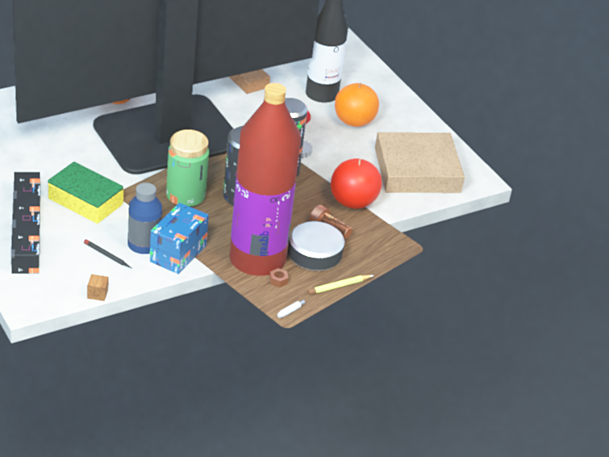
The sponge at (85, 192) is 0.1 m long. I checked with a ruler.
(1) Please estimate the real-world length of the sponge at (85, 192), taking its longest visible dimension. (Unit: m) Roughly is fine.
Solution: 0.1 m
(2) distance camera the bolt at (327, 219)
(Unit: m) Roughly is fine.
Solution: 2 m
